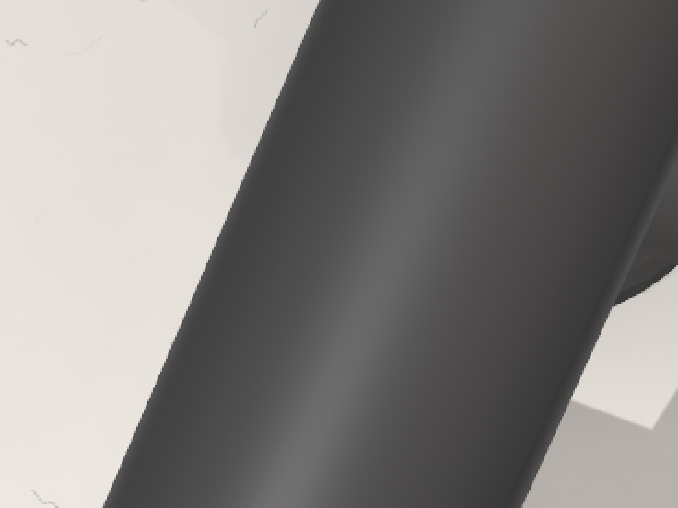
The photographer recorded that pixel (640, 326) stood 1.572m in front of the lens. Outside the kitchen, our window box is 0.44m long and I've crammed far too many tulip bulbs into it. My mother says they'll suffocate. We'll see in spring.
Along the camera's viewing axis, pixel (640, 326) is 1.572m out.
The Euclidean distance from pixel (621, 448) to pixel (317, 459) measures 0.645m.
